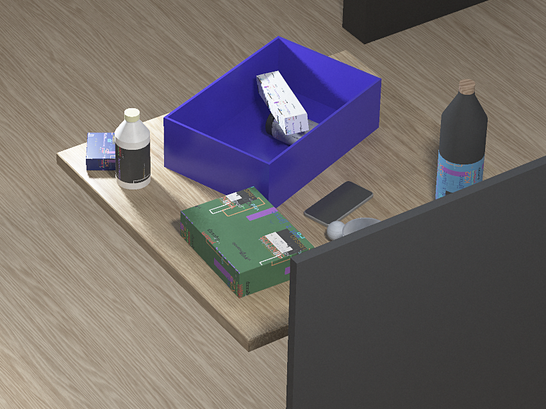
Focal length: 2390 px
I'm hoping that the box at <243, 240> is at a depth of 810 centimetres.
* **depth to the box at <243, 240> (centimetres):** 449
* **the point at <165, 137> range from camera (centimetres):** 473
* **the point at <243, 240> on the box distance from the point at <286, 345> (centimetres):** 100
